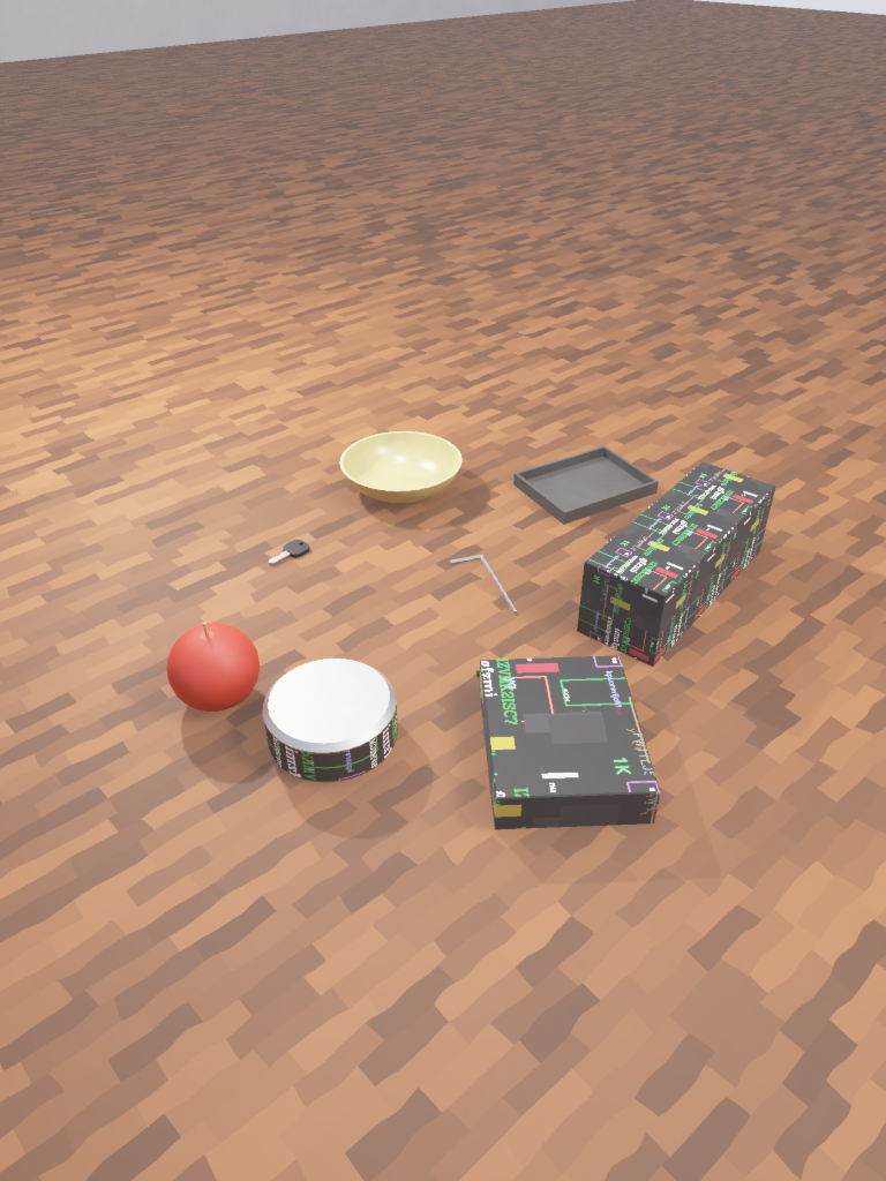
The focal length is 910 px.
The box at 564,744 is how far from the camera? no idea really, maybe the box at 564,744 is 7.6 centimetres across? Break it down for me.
Physical size ≈ 9.7 cm
Opposite edges: (486, 744), (644, 738)
Size in pixels = √((644 - 486)² + (744 - 738)²) = 158 px
Distance = focal length · physical size / size in pixels = 910 · 9.7 / 158 = 55.9 cm
